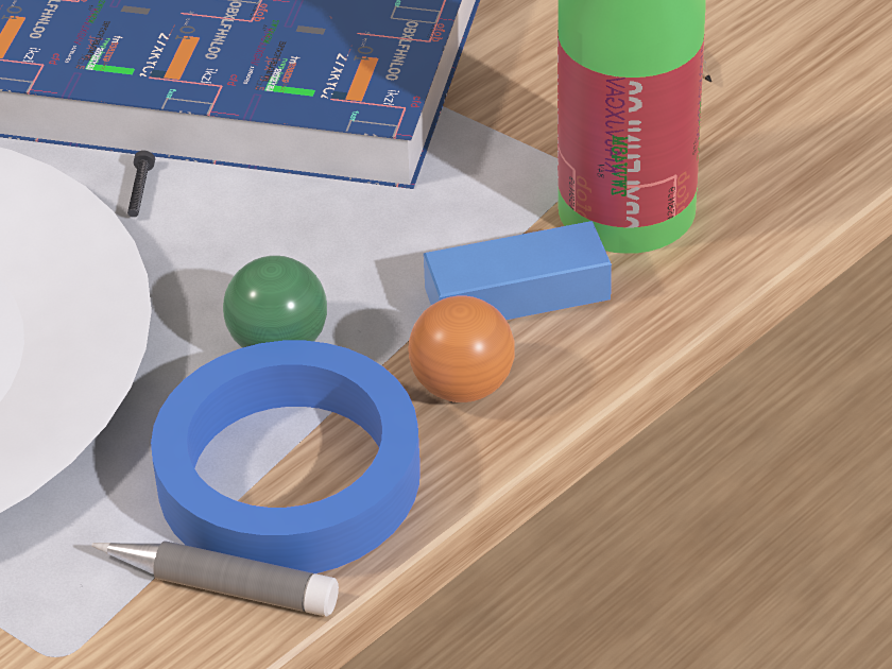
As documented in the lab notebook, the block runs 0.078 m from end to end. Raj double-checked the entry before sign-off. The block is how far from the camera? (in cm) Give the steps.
Actual size = 7.8 cm (given)
Endpoints: (427, 293), (607, 259)
Size in the image = sqrt((607 - 427)^2 + (293 - 259)^2) = 183 px
Focal length ≈ 2510 px
Depth = focal length * actual size / size in the image = 2510 * 7.8 / 183 = 107.0 cm
